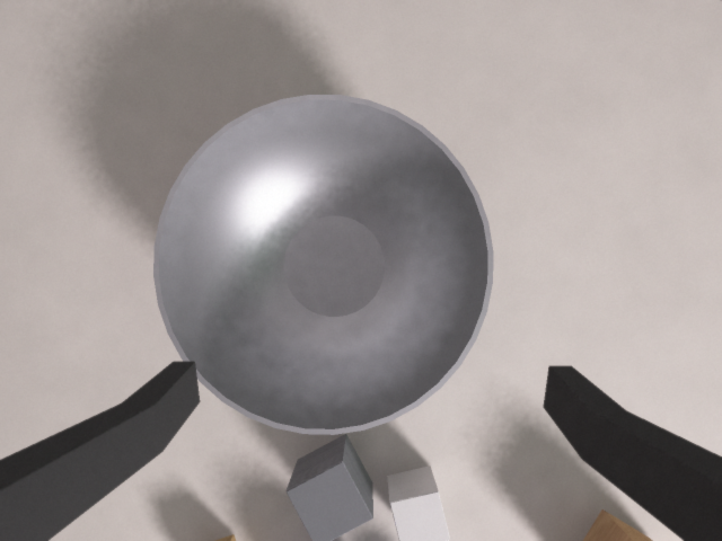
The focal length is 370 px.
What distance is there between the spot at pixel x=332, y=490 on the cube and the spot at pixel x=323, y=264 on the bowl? roughly 15.1 cm
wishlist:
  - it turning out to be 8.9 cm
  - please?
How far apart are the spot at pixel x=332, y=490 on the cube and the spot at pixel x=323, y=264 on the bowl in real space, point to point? The distance is about 15.1 cm.
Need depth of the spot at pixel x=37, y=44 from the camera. Looks like 28.6 cm.
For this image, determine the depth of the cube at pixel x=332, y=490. Maybe 23.9 cm.
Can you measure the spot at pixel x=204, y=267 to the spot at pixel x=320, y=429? The distance is about 12.5 cm.
